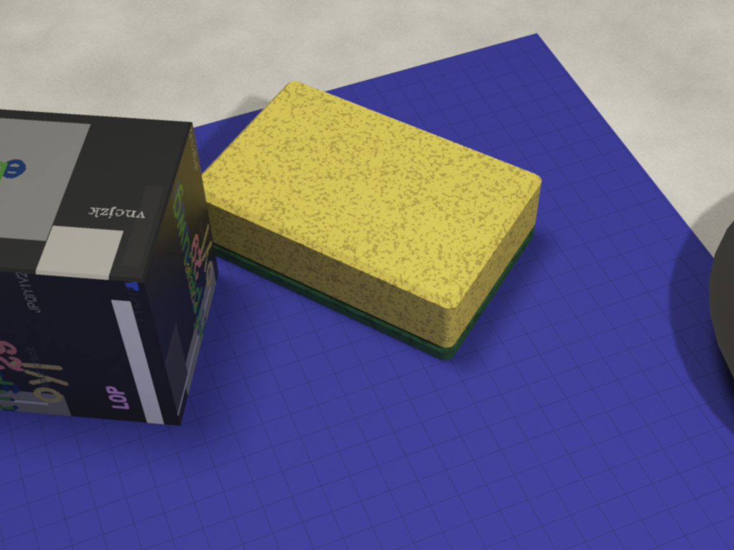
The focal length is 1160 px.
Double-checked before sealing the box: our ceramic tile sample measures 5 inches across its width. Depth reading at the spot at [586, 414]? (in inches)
15 inches.
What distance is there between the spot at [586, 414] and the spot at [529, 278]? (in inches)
2 inches.
